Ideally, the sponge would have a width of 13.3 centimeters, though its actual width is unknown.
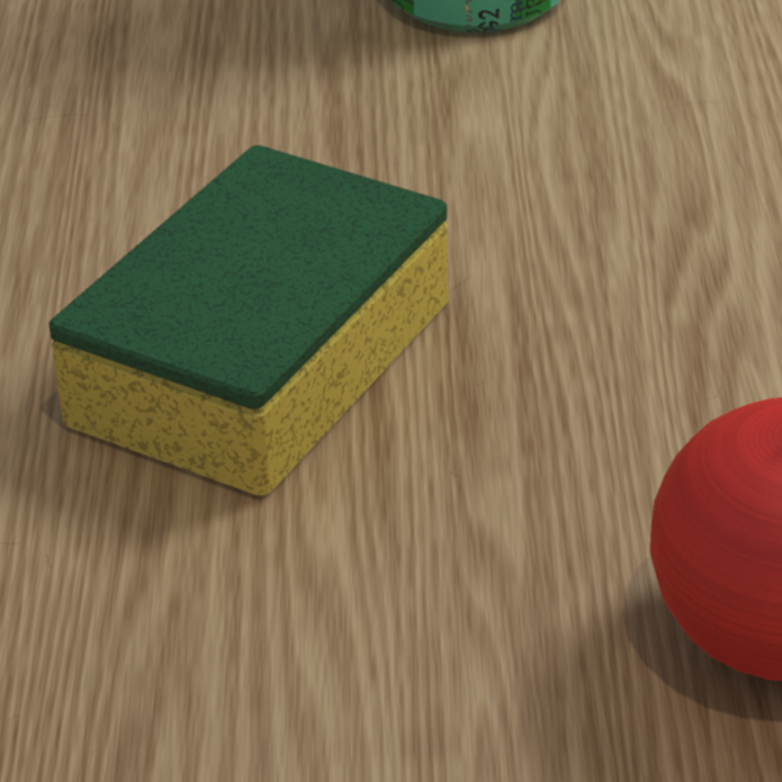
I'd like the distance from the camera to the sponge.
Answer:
Approx. 62.3 centimeters.
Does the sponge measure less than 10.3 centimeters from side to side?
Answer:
Yes.
